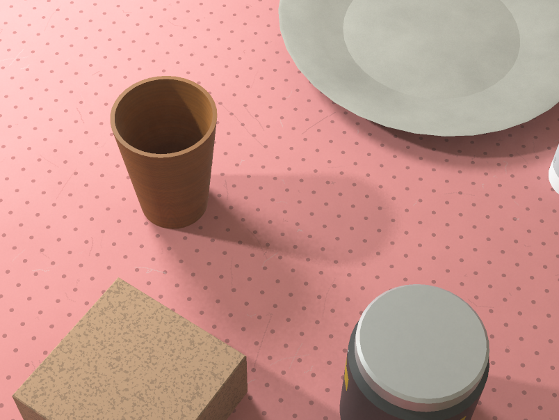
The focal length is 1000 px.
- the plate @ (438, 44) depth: 33.3 in
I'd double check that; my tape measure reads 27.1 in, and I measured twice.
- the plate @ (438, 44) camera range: 27.1 in
